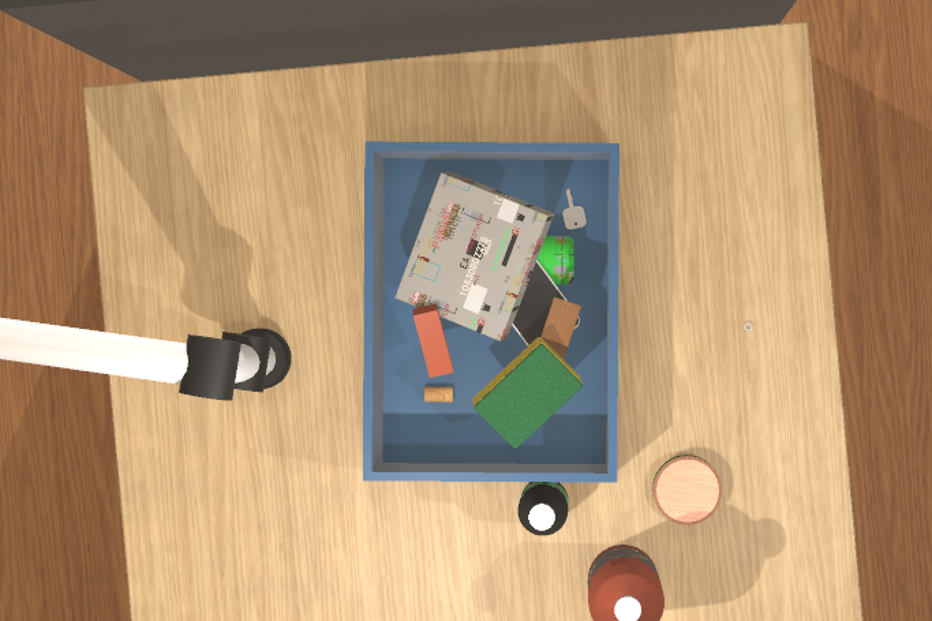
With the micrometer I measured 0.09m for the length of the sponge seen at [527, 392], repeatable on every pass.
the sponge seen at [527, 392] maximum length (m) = 0.09
